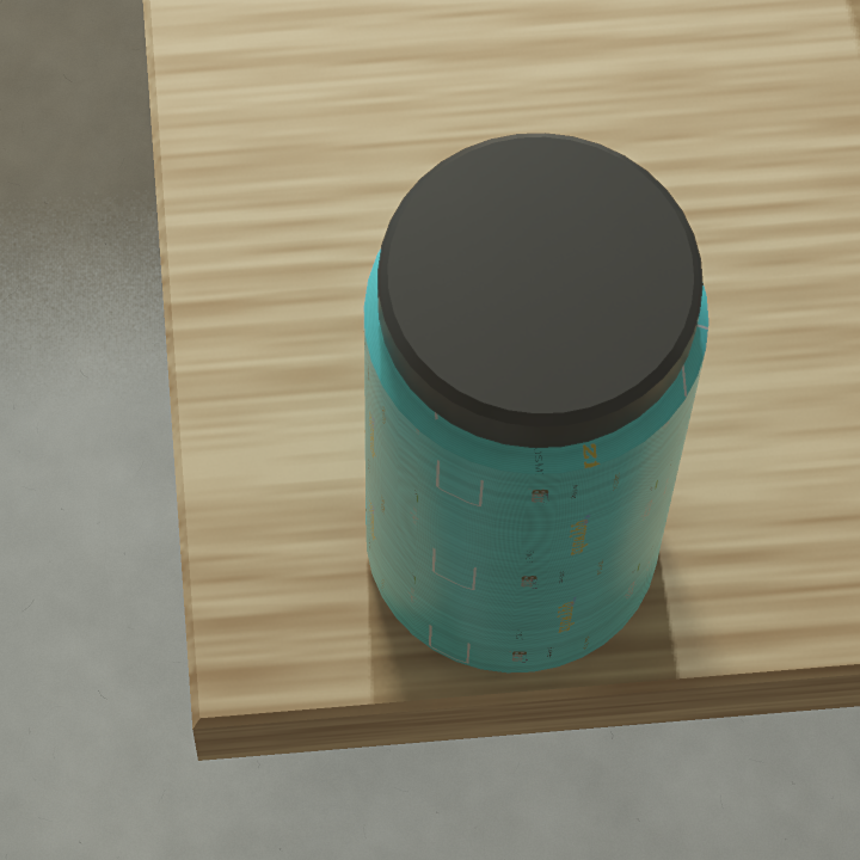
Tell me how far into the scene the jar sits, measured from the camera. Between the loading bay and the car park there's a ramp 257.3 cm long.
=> 63.2 cm.
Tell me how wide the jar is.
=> 7 cm.
